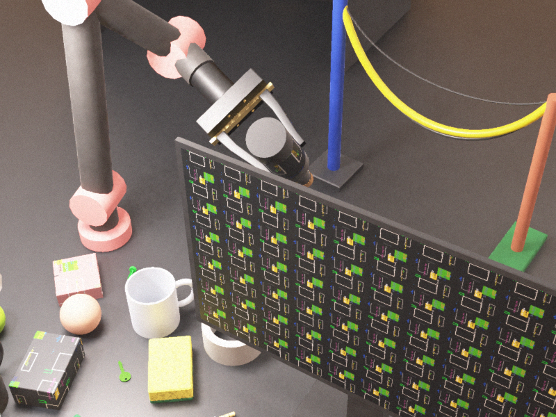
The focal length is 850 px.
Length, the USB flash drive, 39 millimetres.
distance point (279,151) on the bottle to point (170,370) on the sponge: 390 millimetres.
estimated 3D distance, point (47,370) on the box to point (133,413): 147 millimetres.
